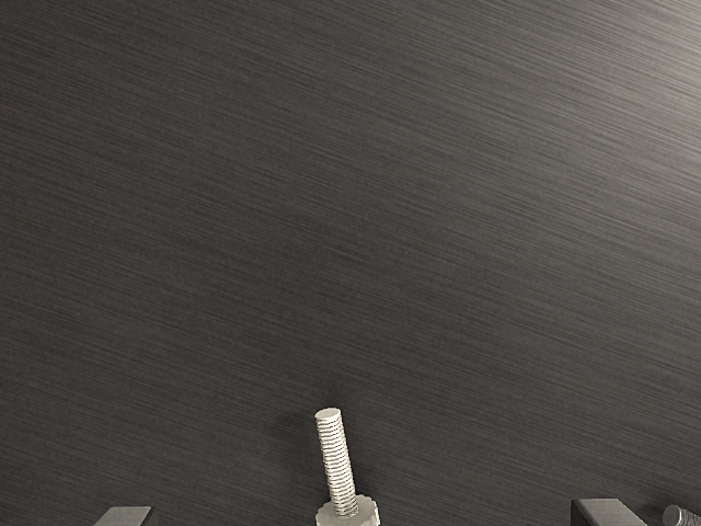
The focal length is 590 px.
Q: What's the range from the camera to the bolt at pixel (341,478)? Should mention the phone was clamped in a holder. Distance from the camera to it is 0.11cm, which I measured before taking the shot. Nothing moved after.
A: That 0.11cm doesn't fit this picture. I'd estimate 13.2cm.
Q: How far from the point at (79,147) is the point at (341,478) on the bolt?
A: I get 9.4cm.
